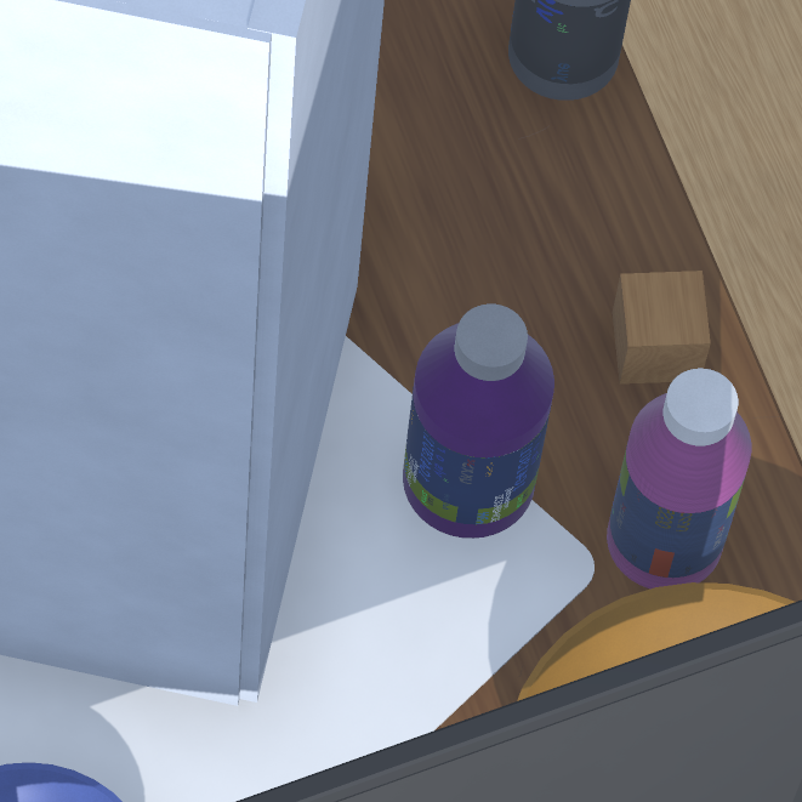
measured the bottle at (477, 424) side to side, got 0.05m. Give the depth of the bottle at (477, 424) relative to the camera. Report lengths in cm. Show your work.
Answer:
Real size = 5.0 cm (from the question)
Endpoints: (411, 411), (545, 430)
Size in pixels = √((545 − 411)² + (430 − 411)²) = 135 px
Focal length ≈ 4070 px
Depth = focal length × real size ÷ size in pixels = 4070 × 5.0 ÷ 135 = 150.7 cm
